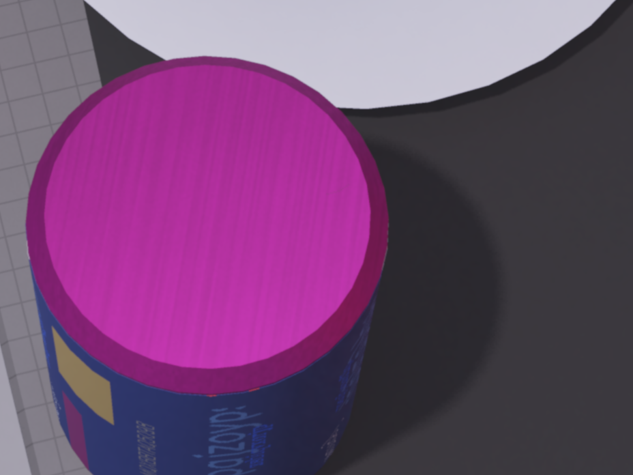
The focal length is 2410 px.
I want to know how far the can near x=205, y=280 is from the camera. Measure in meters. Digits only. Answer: 0.482
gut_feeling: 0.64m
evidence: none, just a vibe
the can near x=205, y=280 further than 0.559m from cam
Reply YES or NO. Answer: NO
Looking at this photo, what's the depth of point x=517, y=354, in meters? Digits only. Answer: 0.596
